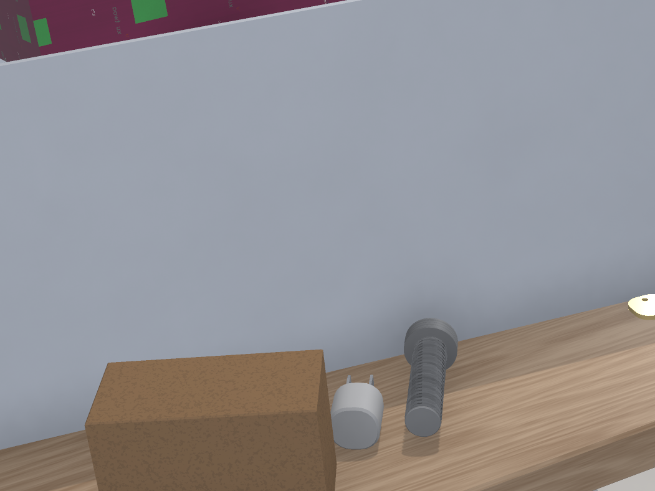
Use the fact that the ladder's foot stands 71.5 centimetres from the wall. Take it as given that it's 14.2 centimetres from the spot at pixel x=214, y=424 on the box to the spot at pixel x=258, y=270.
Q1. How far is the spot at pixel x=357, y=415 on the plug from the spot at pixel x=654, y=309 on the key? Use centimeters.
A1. 21.8 centimetres

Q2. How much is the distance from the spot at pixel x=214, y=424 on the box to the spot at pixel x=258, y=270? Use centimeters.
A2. 14.2 centimetres

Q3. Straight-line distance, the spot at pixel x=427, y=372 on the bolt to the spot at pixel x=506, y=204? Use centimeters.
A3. 11.6 centimetres

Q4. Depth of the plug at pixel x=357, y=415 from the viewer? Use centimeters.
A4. 71.9 centimetres

